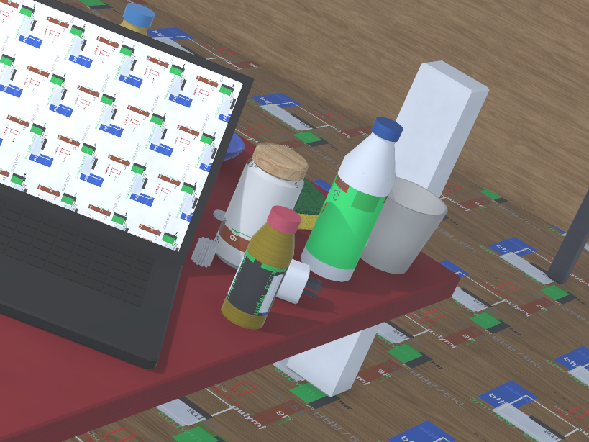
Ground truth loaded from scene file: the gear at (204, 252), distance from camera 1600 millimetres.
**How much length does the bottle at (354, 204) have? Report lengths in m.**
0.15 metres

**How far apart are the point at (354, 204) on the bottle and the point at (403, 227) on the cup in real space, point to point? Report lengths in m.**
0.09 metres

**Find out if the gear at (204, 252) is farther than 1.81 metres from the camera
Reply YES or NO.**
NO

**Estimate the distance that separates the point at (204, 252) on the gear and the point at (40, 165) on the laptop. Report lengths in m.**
0.16 metres

